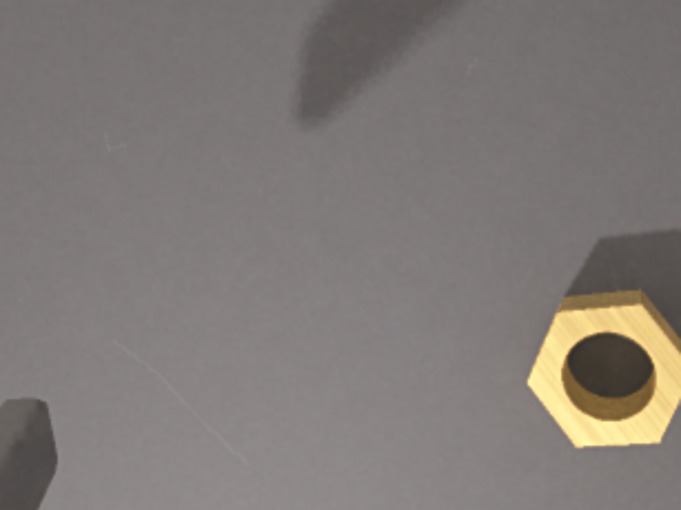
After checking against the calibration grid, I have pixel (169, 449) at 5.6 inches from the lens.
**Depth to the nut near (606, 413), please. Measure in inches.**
about 4.5 inches

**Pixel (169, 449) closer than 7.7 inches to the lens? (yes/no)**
yes

